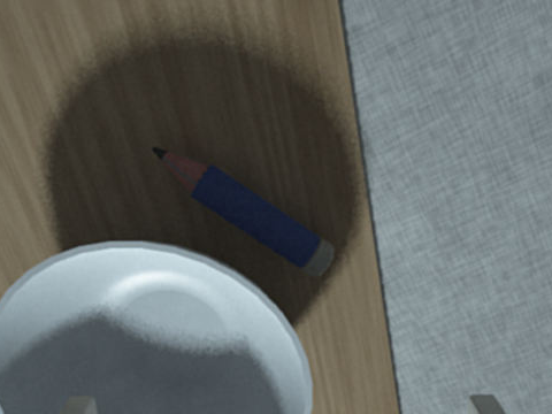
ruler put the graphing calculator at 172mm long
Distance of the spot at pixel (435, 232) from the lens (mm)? About 198 mm from the camera.
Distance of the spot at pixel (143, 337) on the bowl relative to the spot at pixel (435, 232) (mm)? About 162 mm, straight-line.
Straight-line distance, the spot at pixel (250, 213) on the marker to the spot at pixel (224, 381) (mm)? I get 106 mm.
